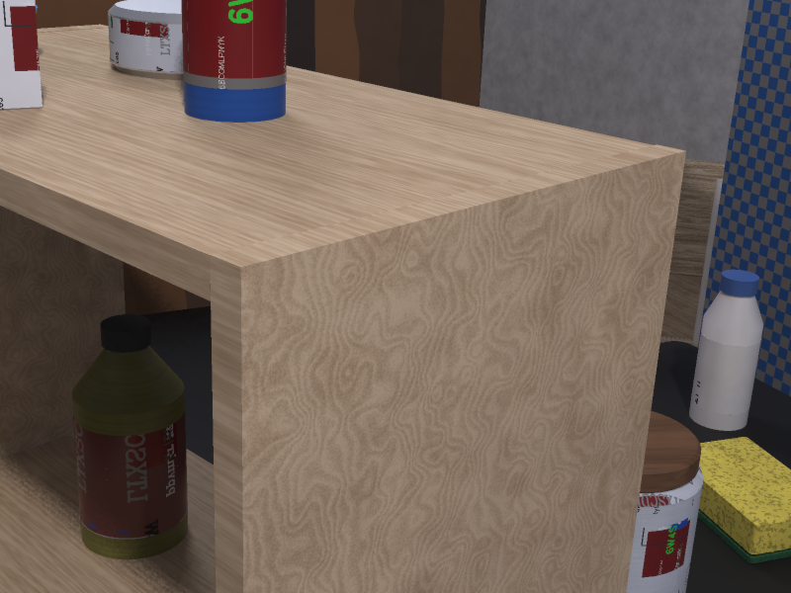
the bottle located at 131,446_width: 0.067 meters.
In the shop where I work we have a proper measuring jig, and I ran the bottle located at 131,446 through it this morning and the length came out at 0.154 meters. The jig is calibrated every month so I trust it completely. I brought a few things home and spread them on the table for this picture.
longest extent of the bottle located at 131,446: 0.154 meters.
